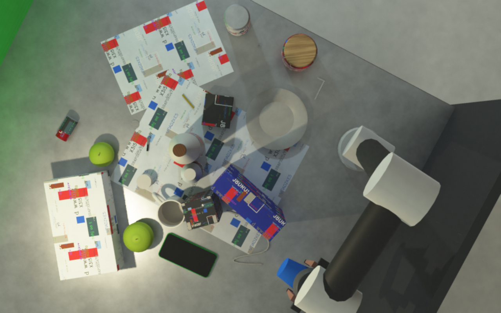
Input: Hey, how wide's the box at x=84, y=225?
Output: Approximately 0.5 feet.
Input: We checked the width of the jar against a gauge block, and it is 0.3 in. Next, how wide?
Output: 0.3 in can't be right. It looks like about 0.3 feet.
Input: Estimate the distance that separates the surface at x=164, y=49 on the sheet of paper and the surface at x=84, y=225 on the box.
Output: Approximately 1.7 feet.
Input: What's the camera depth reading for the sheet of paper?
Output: Approximately 6.5 feet.
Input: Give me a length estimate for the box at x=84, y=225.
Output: Approximately 0.9 feet.
